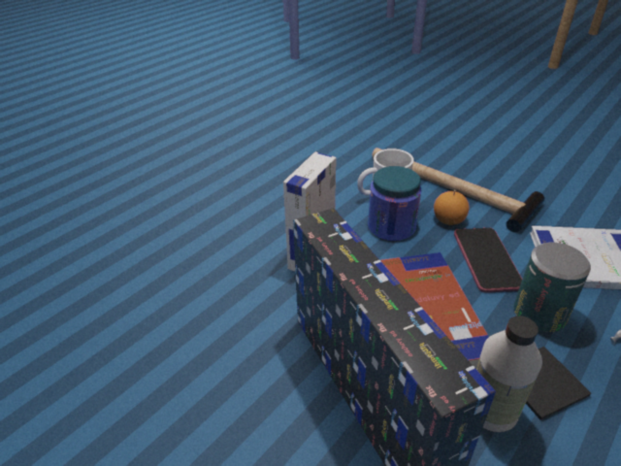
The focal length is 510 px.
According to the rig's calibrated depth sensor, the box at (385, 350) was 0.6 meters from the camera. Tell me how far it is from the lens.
0.6 meters

